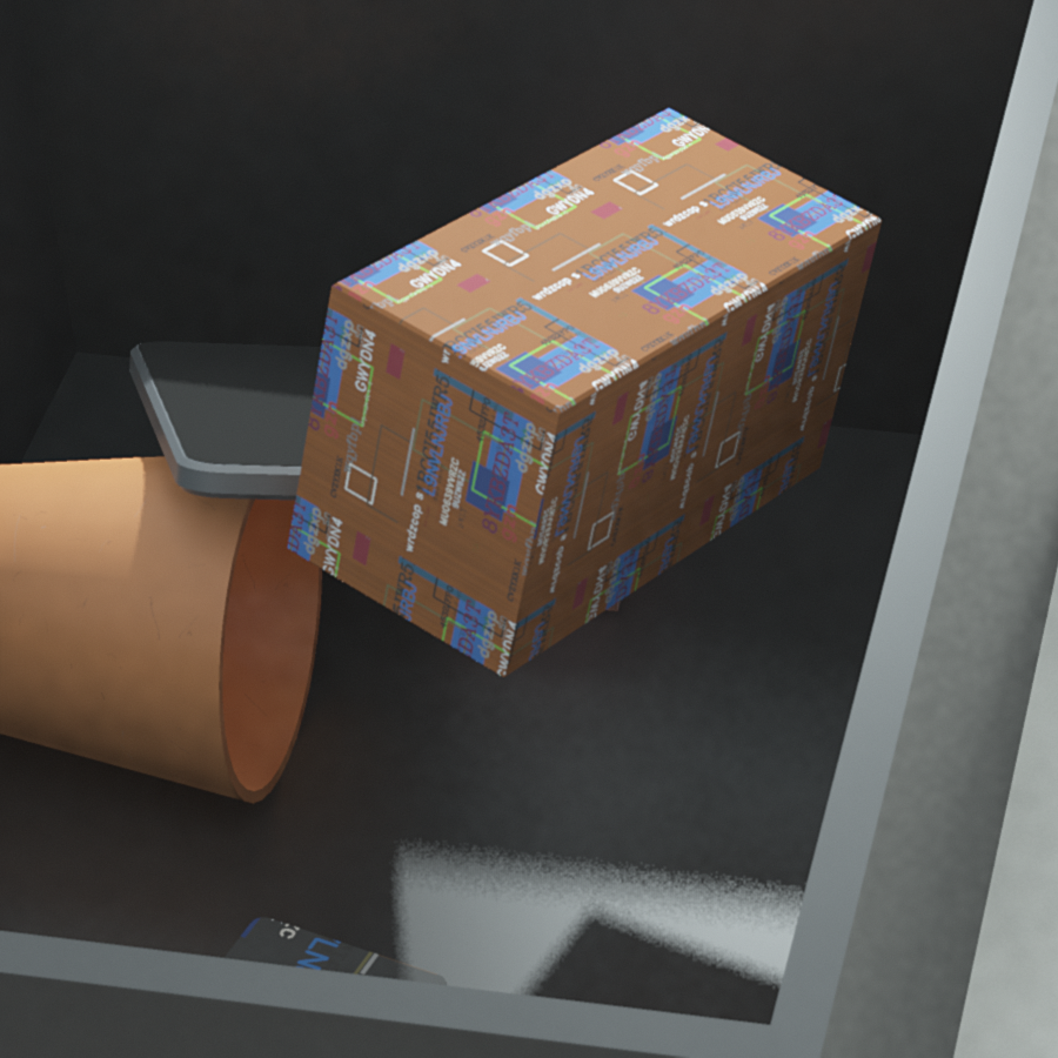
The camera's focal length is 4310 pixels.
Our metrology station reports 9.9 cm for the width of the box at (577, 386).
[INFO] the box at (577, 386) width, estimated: 9.9 cm
